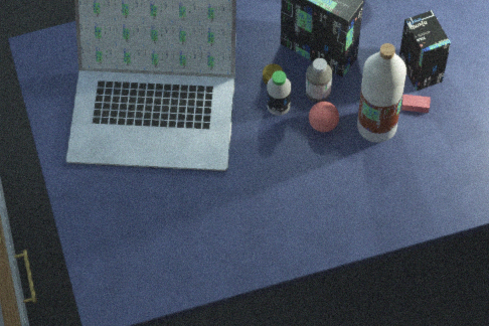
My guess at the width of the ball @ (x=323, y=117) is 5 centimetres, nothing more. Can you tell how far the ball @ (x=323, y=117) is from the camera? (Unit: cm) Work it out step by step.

Actual size ≈ 6.4 cm
Edge pixels: (309, 116), (338, 116)
Size in the image = 338 - 309 = 29 px
Focal length ≈ 1400 px
Distance = focal length * actual size / size in the image = 1400 * 6.4 / 29 = 309.0 cm
